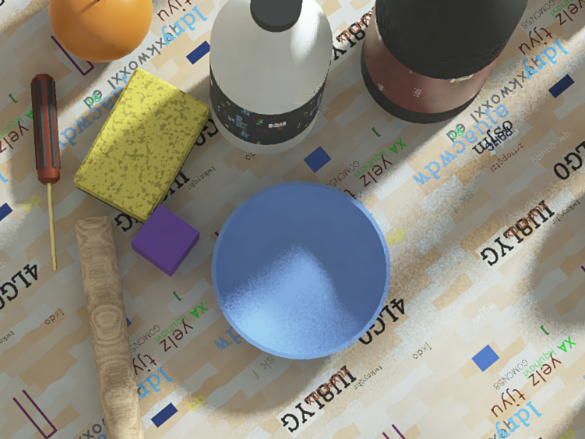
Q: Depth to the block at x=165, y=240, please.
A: about 1.67 meters
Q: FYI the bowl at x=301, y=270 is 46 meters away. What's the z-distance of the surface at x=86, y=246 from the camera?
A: about 1.67 meters
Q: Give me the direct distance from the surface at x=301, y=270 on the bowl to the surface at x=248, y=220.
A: about 0.05 meters
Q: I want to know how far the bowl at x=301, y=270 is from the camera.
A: 46 meters can't be right. It looks like about 1.7 meters.
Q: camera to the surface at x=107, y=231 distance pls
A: about 1.68 meters
